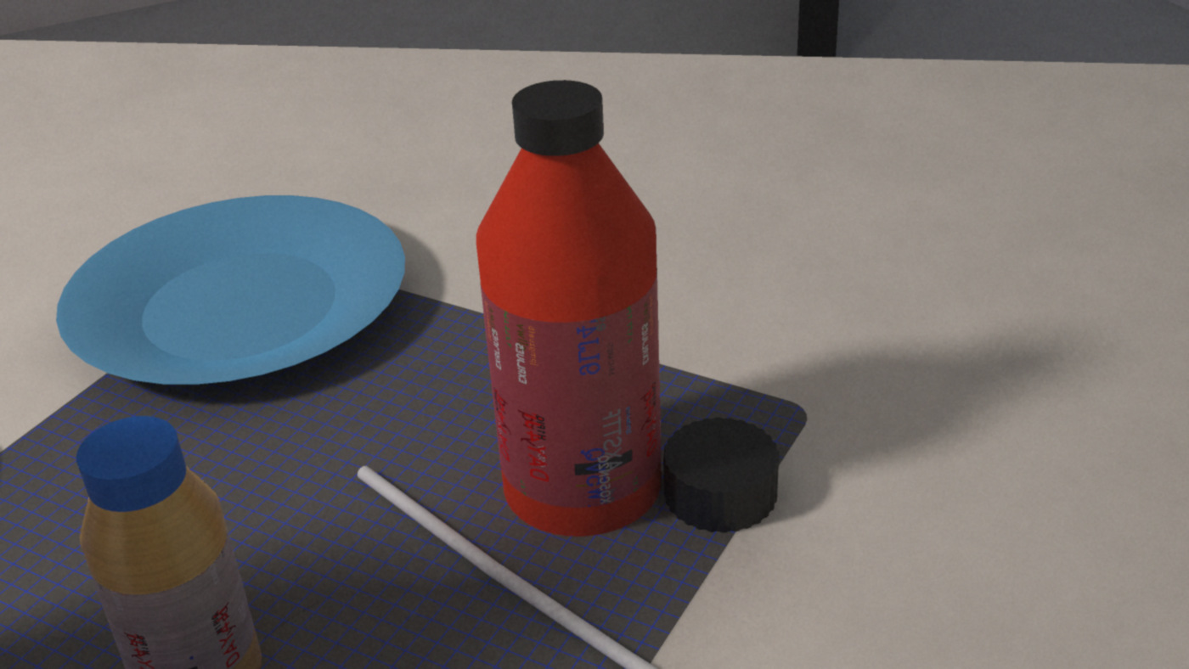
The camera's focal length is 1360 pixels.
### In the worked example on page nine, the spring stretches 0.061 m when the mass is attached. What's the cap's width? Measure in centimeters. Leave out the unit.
4.3

